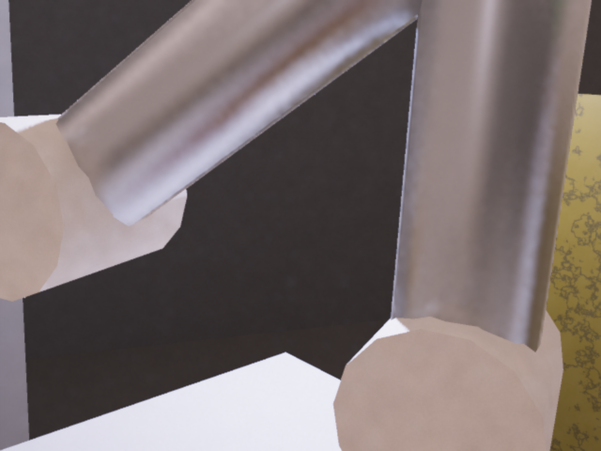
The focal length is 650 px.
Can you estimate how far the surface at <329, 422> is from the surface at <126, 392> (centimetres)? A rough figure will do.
roughly 205 cm
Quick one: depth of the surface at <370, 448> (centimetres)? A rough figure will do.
roughly 32 cm
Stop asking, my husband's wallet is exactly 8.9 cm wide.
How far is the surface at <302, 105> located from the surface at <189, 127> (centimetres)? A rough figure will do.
roughly 263 cm
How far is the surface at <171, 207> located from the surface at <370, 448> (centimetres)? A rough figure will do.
roughly 20 cm
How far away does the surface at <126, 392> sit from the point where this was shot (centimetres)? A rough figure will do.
roughly 248 cm
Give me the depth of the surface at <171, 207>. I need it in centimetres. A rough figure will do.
roughly 42 cm
